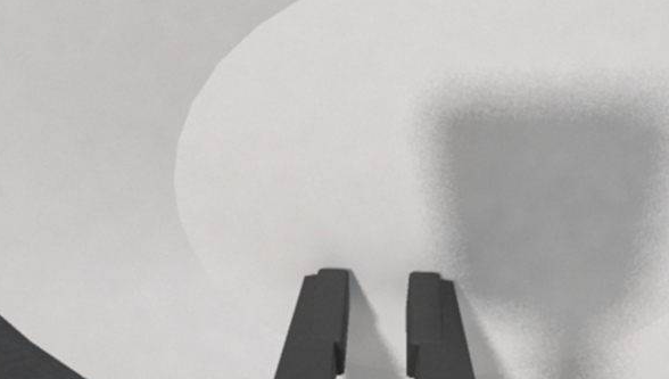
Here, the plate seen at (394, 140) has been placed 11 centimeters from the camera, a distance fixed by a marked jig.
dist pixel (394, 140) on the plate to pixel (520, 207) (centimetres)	3
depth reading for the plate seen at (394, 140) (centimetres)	11
